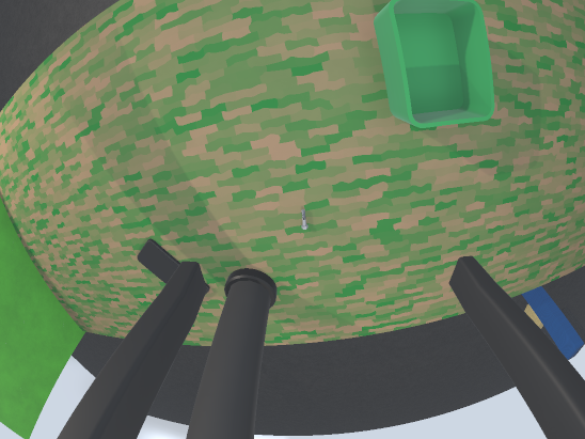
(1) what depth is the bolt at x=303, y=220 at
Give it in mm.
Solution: About 363 mm.
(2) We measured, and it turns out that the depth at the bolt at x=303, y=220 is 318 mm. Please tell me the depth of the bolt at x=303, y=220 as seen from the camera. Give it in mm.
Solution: 318 mm.
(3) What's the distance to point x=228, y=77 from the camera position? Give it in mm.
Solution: About 246 mm.
